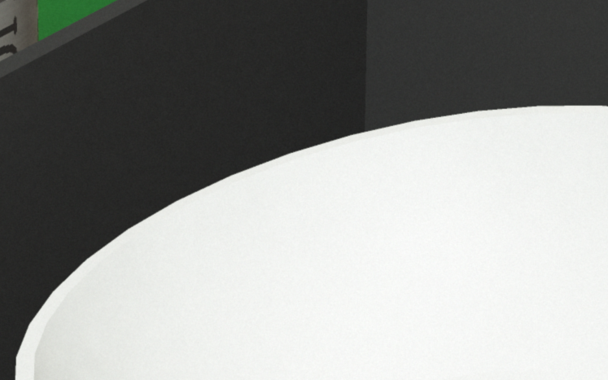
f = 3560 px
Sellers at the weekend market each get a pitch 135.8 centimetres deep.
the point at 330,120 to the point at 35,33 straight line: 6.3 centimetres
